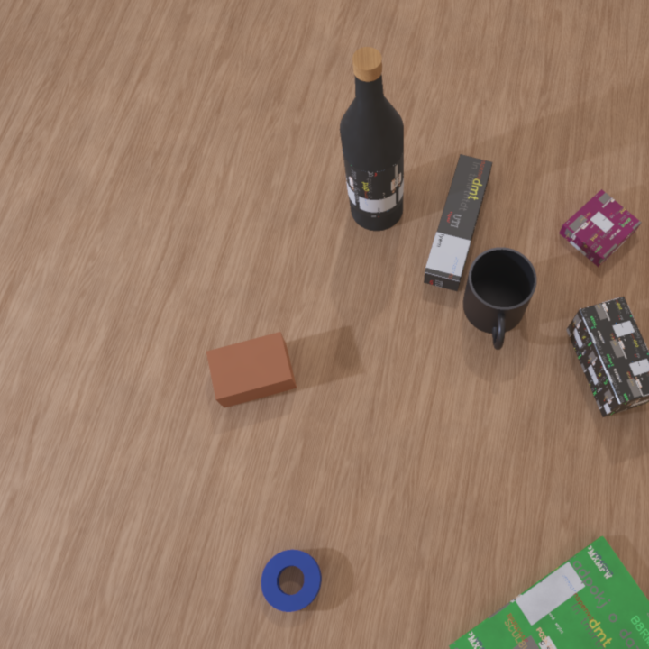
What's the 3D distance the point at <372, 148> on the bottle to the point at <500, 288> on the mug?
271 millimetres

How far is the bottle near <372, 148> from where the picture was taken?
795 millimetres

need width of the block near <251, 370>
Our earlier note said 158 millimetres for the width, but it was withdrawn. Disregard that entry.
98 millimetres

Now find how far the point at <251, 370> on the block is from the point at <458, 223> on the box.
338 millimetres

